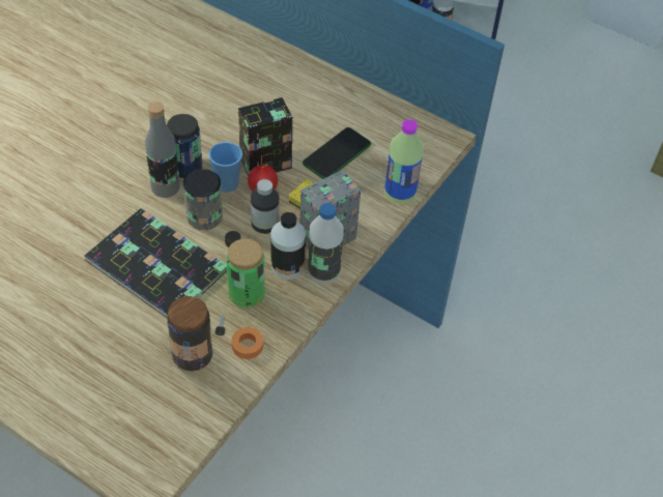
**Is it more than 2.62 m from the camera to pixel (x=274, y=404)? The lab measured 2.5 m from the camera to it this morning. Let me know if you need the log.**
nope

